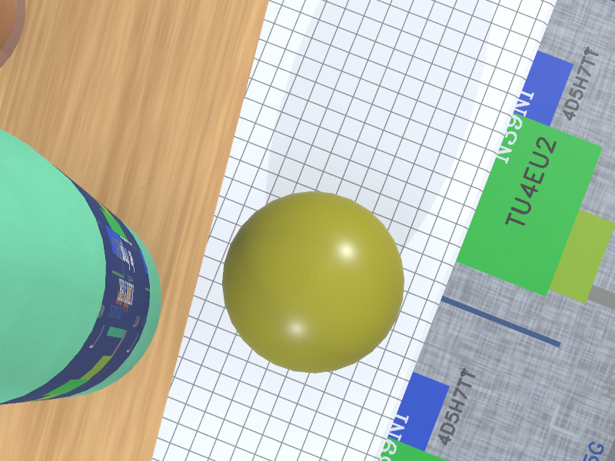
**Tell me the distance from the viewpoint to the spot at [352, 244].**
About 48.7 centimetres

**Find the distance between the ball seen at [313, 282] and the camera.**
About 48 centimetres

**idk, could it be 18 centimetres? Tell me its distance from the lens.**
About 48 centimetres

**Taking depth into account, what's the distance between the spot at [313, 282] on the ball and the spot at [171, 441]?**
About 10.4 centimetres

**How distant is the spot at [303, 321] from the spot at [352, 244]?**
About 3.2 centimetres

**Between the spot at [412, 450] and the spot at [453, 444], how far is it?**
About 4.2 centimetres

